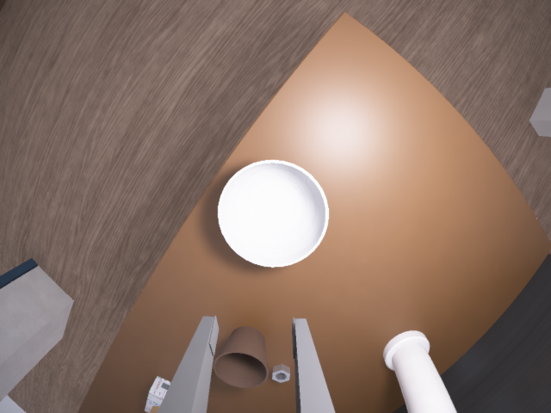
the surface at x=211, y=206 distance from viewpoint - 40.9 cm
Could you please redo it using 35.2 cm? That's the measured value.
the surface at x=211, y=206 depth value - 35.2 cm
